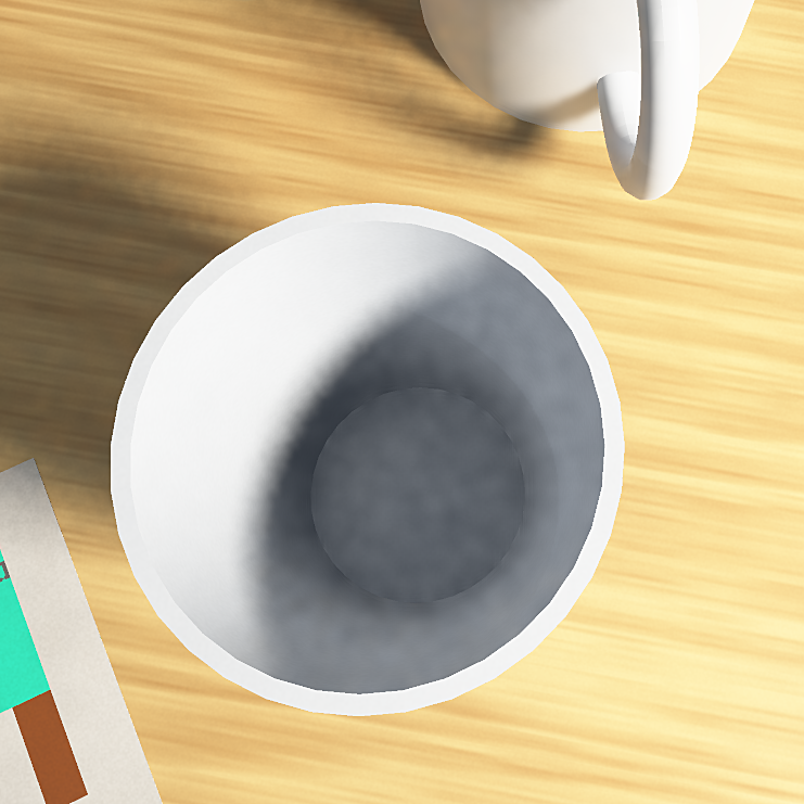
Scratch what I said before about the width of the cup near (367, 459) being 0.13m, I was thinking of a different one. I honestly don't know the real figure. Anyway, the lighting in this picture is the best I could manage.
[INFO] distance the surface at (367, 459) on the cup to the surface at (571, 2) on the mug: 0.109m
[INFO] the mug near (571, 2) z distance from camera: 0.207m
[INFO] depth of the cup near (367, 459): 0.242m
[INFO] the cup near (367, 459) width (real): 0.077m
